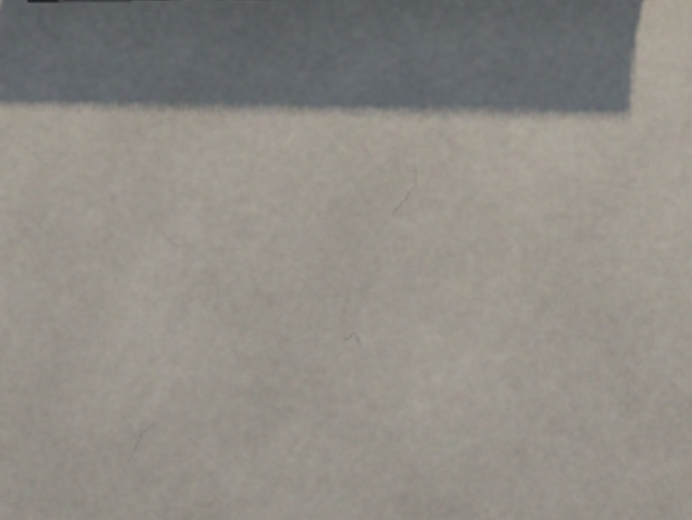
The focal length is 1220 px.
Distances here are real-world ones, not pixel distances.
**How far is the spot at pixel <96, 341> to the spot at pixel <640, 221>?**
15.4 cm

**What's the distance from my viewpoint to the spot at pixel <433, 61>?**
34.7 cm

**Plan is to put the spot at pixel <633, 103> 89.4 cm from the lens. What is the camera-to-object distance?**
32.6 cm

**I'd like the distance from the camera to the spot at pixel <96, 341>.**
34.9 cm

